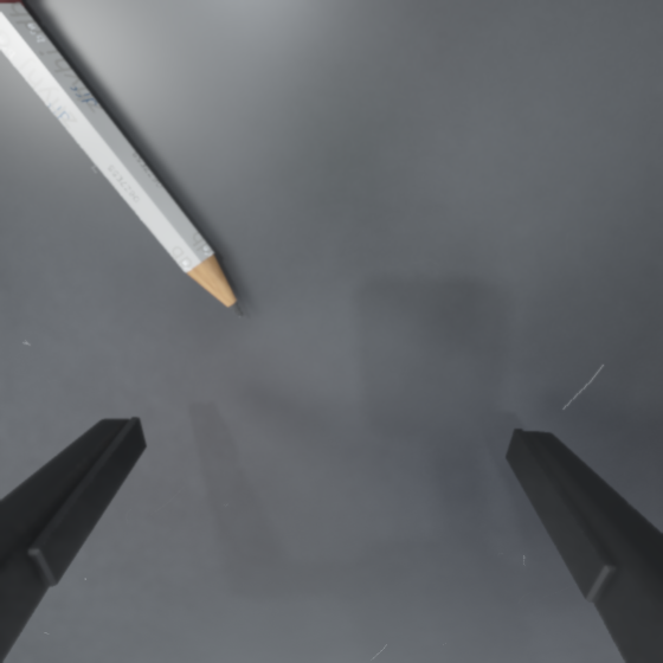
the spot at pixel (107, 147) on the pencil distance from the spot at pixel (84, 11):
1.1 in.
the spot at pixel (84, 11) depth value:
3.1 in.
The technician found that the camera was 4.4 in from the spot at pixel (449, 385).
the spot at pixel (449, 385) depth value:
4.4 in.
